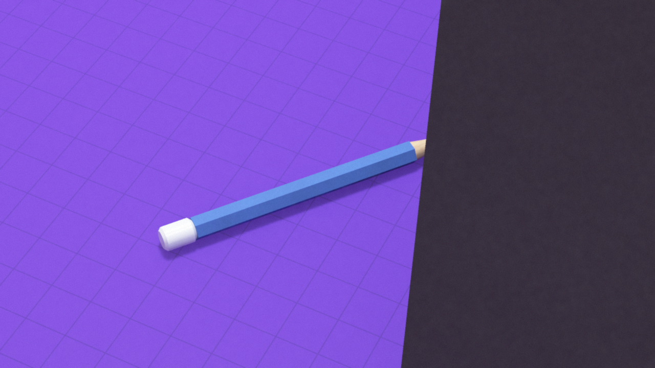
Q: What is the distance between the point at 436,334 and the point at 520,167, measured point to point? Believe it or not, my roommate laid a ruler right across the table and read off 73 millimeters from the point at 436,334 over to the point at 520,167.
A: 73 millimeters
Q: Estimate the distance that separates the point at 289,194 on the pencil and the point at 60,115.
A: 94 millimeters
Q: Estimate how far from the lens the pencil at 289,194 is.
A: 460 millimeters
